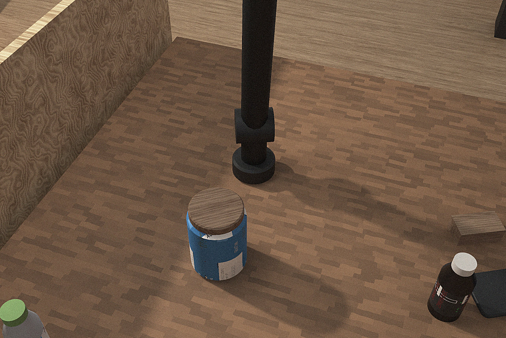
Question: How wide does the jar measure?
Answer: 3.3 inches

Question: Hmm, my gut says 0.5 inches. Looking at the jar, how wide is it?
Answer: 3.3 inches

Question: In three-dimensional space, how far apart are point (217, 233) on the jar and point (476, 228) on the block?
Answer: 16.6 inches

